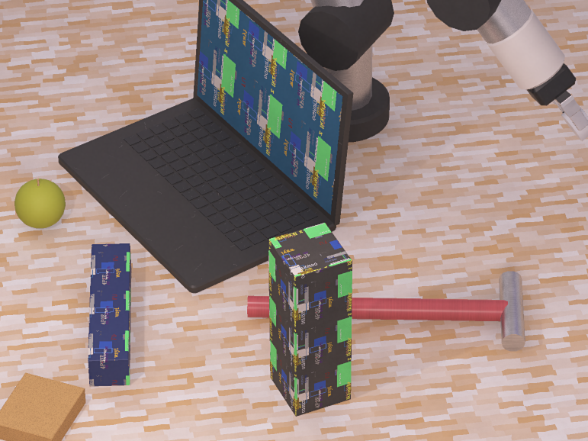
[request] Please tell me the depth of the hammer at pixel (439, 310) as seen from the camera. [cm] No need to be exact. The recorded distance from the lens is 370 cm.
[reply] 370 cm
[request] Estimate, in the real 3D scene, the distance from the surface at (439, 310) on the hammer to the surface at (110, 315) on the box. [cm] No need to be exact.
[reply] around 45 cm
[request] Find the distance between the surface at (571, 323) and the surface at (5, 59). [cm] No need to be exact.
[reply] around 104 cm
